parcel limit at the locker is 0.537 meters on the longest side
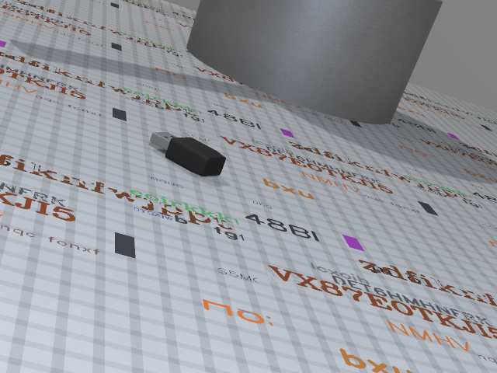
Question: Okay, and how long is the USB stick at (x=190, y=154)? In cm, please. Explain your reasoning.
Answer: Depth: about 46.2 cm
Edge pixels: (152, 133), (221, 170)
Span in the image = sqrt((221 - 152)^2 + (170 - 133)^2) = 78 px
Focal length: about 1020 px
Physical span = depth * span in the image / focal length = 46.2 * 78 / 1020 = 3.5 cm
